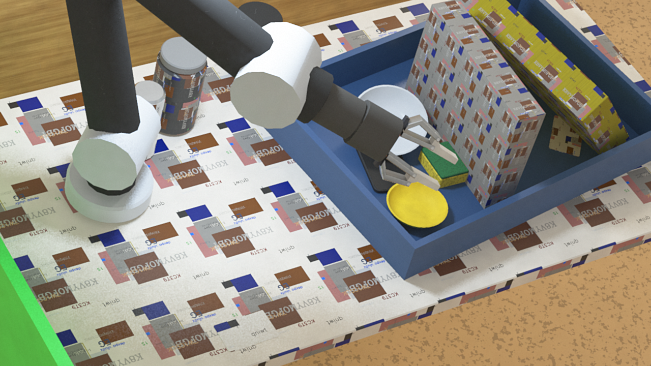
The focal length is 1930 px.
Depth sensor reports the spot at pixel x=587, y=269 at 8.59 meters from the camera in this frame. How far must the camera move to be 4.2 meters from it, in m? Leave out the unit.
4.39
